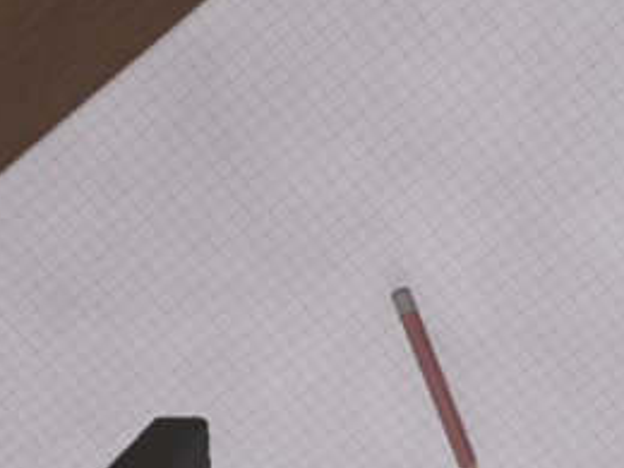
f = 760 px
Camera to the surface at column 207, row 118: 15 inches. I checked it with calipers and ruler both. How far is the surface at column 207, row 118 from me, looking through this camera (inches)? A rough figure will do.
15

